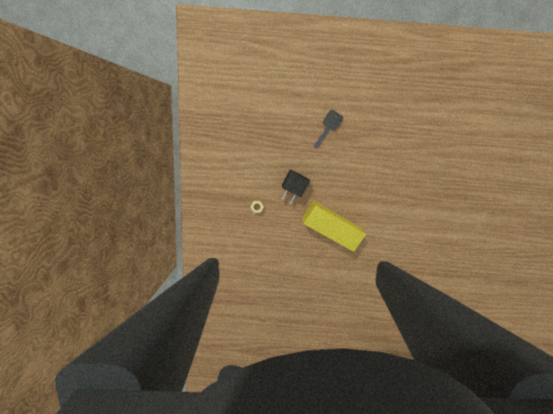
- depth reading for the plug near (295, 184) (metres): 0.35
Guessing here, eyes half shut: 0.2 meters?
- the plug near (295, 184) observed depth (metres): 0.35
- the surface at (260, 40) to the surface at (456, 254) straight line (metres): 0.4
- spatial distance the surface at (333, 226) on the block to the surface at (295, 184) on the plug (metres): 0.08
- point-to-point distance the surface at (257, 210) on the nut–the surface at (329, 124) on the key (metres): 0.15
